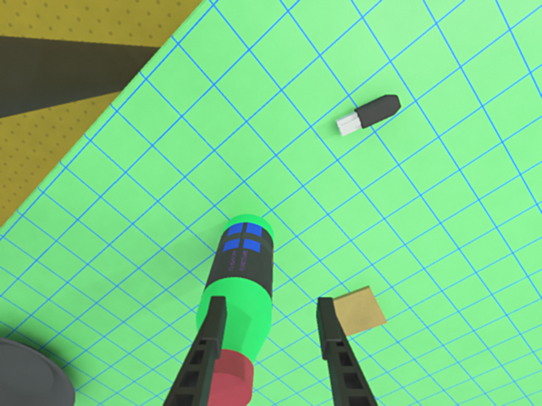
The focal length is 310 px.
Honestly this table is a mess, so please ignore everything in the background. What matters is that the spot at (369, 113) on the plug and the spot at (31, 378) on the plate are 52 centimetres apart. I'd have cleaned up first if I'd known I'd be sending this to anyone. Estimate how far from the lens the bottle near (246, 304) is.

Around 19.3 centimetres

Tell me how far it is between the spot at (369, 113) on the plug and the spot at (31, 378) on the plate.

52 centimetres

